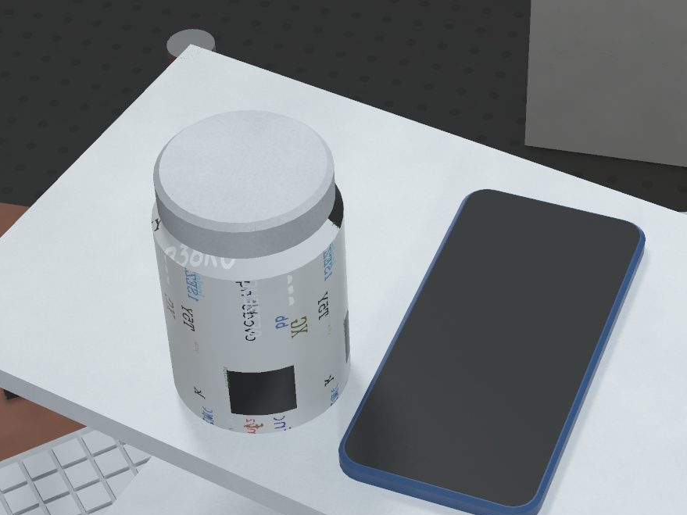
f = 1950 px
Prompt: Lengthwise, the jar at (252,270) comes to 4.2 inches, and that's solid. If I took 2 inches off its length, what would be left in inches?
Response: 2.2 inches.

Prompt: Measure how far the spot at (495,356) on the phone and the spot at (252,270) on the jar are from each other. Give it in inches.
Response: 4.3 inches.

